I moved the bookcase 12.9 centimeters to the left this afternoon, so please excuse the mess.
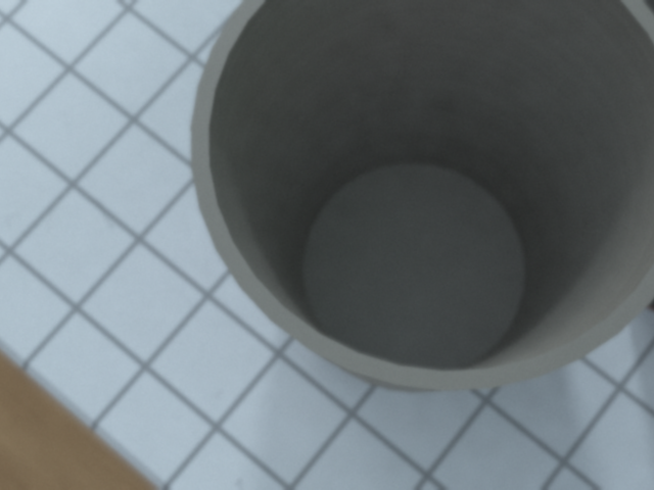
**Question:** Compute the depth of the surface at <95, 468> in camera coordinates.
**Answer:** About 108.2 centimeters

